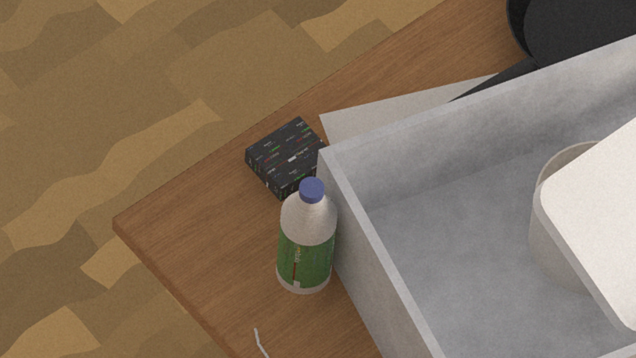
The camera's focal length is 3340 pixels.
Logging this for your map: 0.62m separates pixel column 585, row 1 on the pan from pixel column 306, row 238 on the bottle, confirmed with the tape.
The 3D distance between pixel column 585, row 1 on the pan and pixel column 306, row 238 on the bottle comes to 0.62m.
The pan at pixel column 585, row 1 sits 4.51m from the camera.
